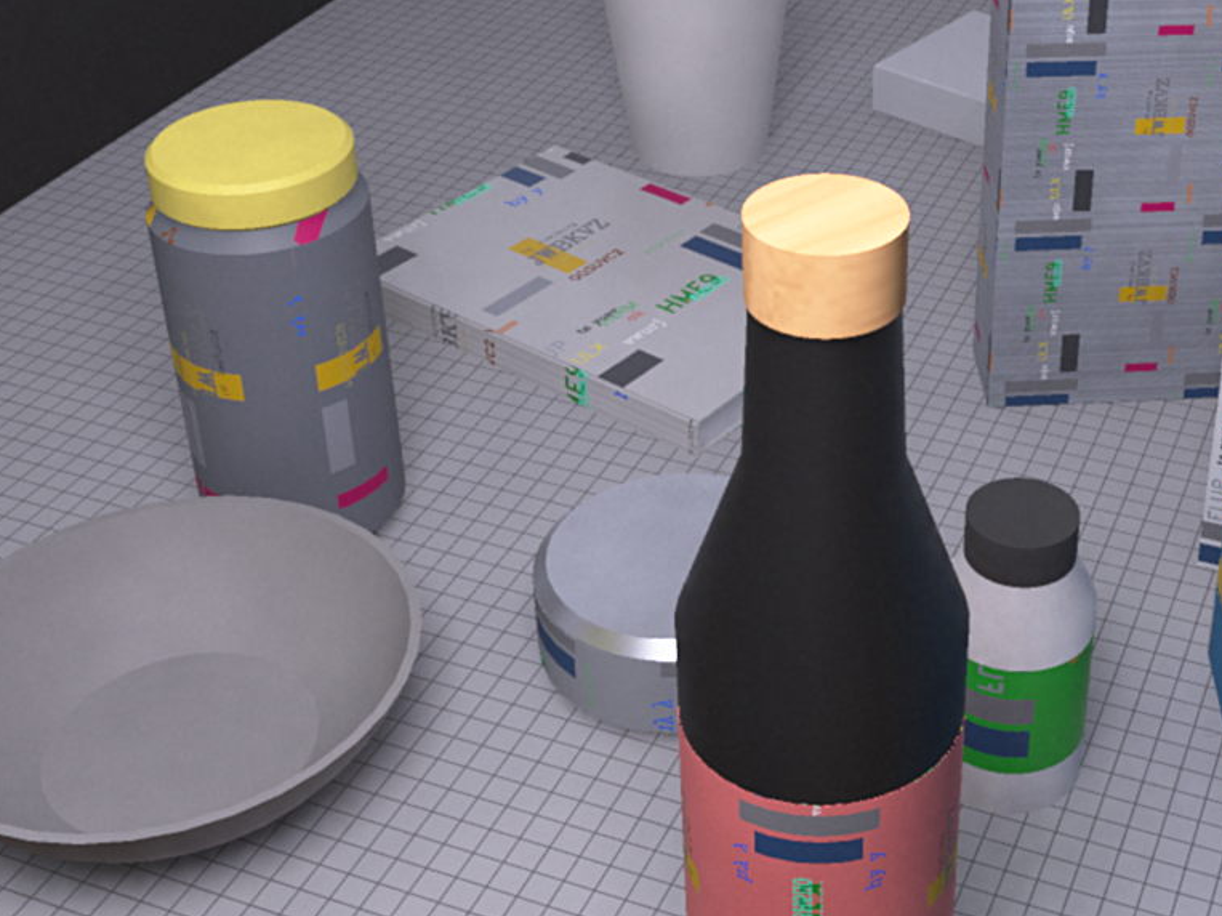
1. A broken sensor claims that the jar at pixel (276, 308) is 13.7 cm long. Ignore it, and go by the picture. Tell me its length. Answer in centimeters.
12.3 centimeters
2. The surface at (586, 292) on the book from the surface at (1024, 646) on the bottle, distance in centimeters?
28.9 centimeters
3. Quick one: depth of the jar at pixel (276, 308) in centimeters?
57.4 centimeters
